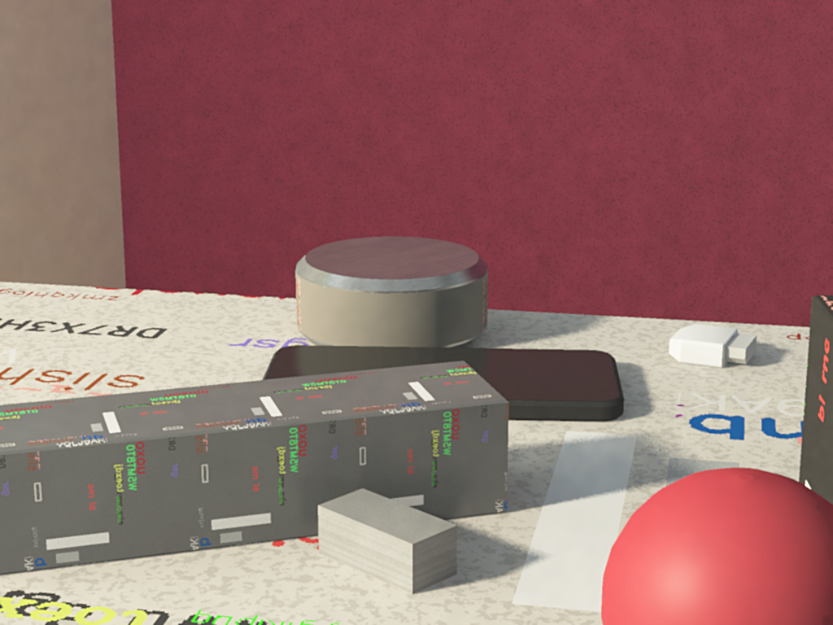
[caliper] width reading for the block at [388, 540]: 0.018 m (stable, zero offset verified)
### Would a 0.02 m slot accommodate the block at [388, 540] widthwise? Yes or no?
Yes

